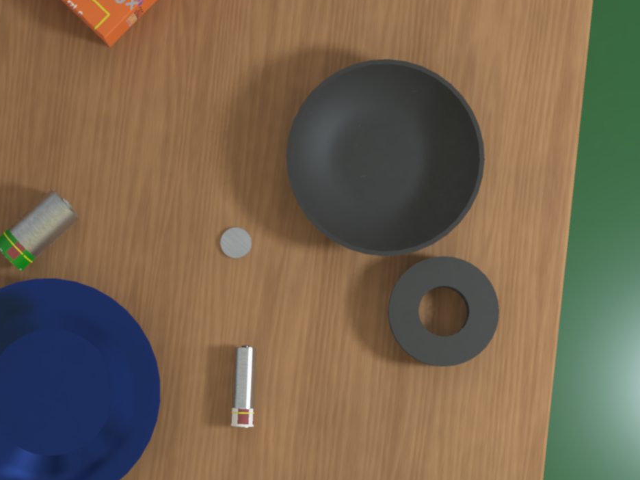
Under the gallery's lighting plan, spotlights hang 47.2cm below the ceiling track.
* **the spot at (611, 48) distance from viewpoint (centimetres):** 163.5
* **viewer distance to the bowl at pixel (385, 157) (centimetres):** 99.3
